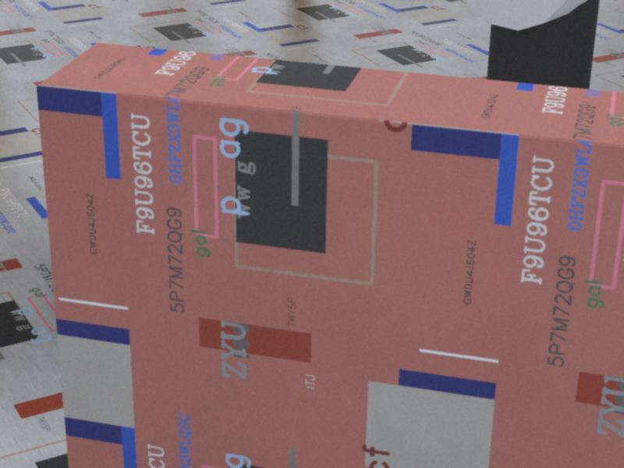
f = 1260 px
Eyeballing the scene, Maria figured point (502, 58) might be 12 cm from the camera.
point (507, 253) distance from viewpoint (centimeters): 46.2
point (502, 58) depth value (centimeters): 89.3
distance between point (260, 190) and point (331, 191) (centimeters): 2.8
